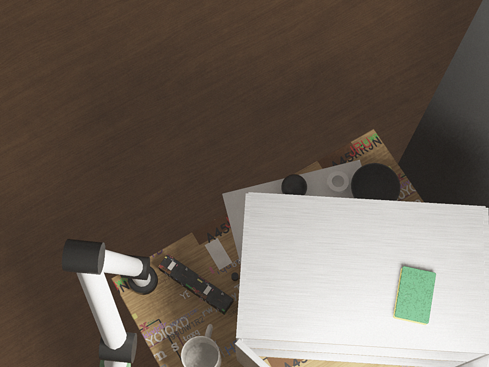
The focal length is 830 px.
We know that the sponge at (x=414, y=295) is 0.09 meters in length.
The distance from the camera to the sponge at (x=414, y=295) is 1.41 meters.
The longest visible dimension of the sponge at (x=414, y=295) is 0.09 meters.
